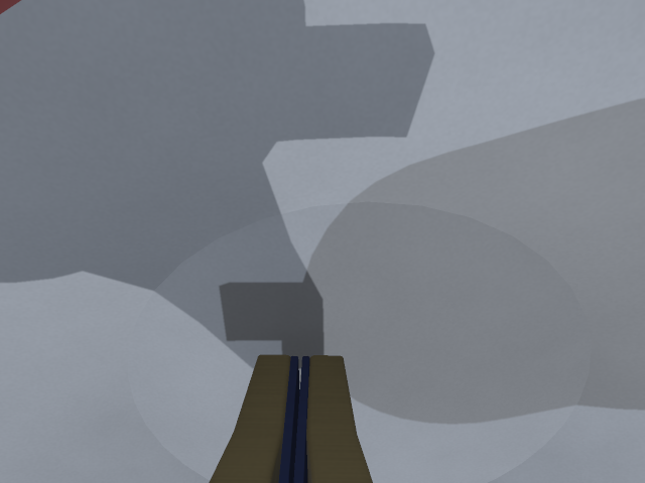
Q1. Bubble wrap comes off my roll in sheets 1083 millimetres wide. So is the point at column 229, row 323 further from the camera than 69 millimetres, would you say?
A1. yes

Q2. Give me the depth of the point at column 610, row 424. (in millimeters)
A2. 111 millimetres

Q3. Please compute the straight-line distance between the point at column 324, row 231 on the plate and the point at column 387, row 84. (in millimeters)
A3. 32 millimetres

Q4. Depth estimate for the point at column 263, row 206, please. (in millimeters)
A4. 79 millimetres

